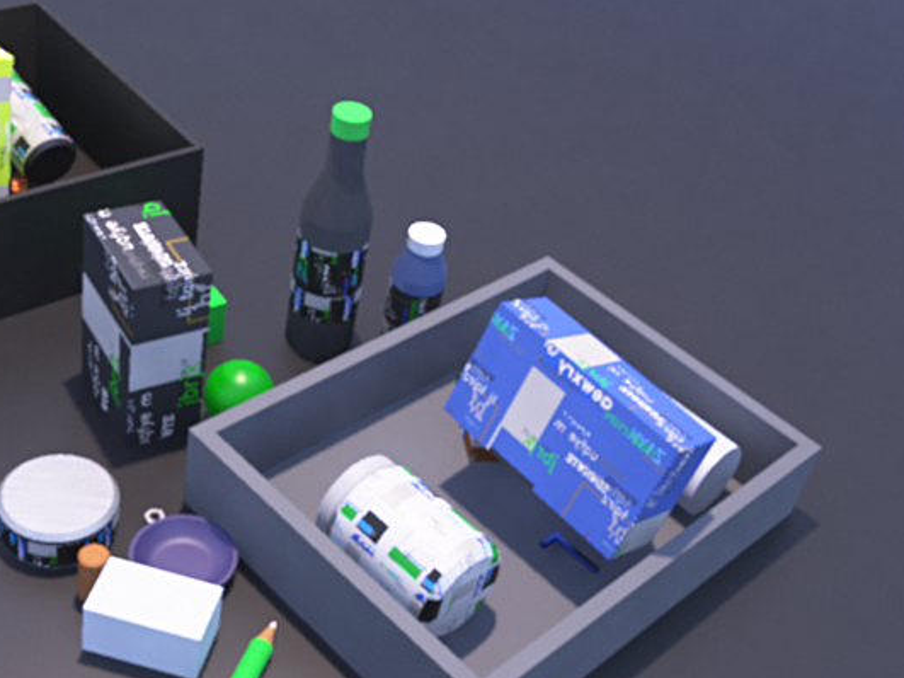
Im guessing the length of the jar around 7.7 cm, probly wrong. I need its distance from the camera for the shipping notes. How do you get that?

Physical size: about 13.4 cm
Opposite edges: (341, 475), (479, 604)
Apparent size = sqrt((479 - 341)^2 + (604 - 475)^2) = 189 px
Focal length: about 1390 px
Distance from the camera = focal length * physical size / apparent size = 1390 * 13.4 / 189 = 98.6 cm
